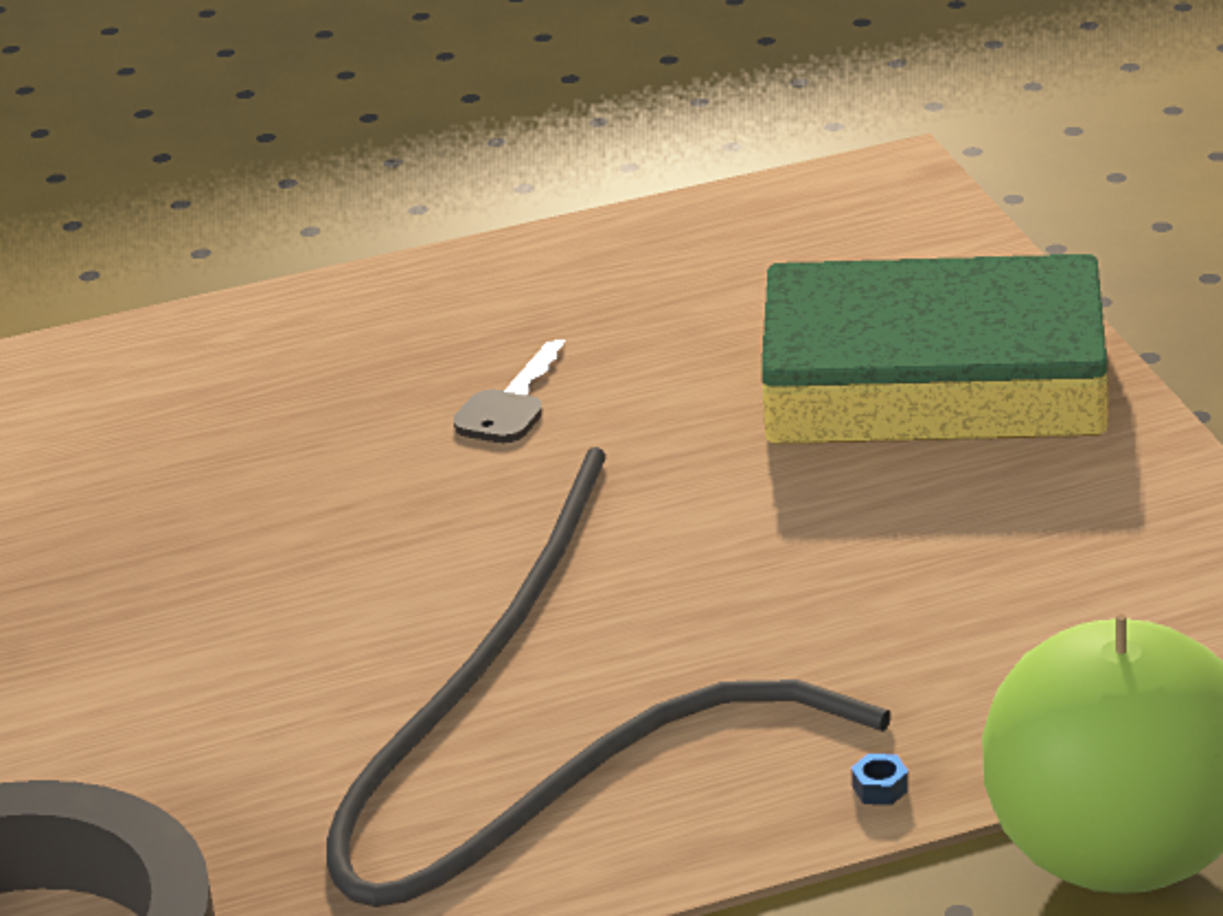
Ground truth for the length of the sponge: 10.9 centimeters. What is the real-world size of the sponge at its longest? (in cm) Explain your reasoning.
Real size = 10.9 cm (as stated)
No estimate is needed, so the answer is 10.9 cm.
